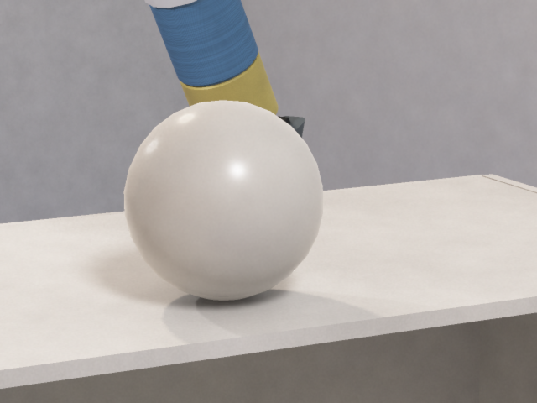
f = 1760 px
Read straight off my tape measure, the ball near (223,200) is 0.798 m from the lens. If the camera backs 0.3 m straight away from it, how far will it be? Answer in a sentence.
Going by the figure you gave, it's 1.098 m.
